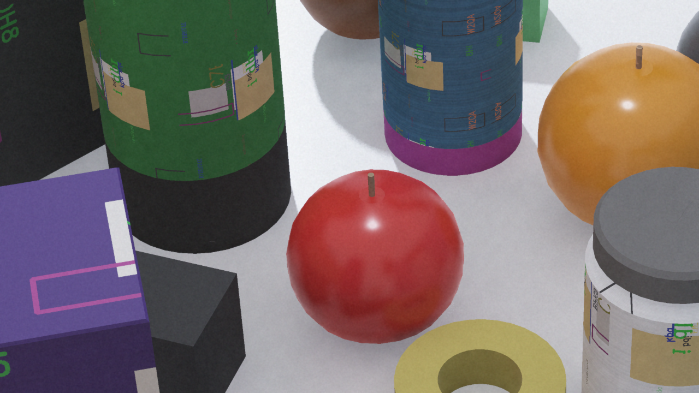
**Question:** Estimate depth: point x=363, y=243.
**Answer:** ~87.1 cm

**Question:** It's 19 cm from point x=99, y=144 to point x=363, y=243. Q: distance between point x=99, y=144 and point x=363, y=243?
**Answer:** 19 cm

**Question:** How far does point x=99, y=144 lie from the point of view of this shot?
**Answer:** ~103 cm

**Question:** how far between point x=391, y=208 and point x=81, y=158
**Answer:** ~19.1 cm

